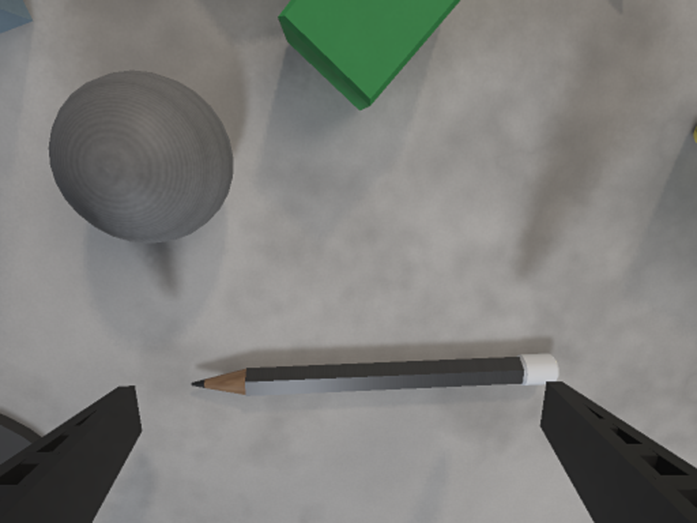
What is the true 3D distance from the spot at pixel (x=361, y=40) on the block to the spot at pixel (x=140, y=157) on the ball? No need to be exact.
5 cm
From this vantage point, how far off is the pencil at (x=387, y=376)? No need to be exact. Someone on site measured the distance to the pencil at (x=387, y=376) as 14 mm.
14 mm can't be right. It looks like about 14 cm.
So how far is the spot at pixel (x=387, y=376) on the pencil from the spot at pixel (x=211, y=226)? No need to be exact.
7 cm
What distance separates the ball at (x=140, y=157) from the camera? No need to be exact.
9 cm
